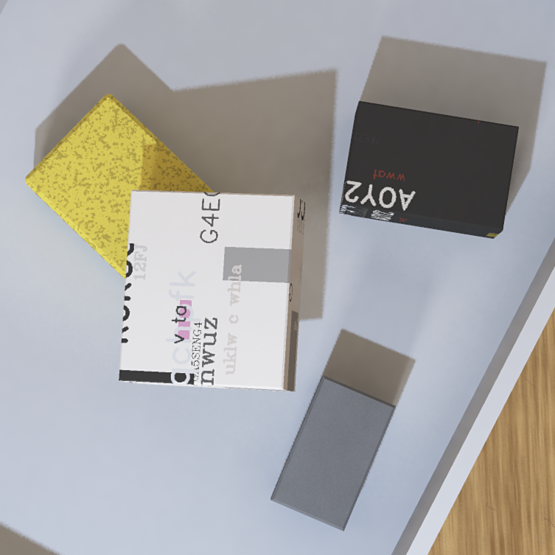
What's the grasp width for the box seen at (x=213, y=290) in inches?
3.1 inches
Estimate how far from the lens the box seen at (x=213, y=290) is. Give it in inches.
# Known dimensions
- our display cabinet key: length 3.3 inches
36.3 inches
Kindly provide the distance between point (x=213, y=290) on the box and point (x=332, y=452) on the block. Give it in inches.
3.8 inches
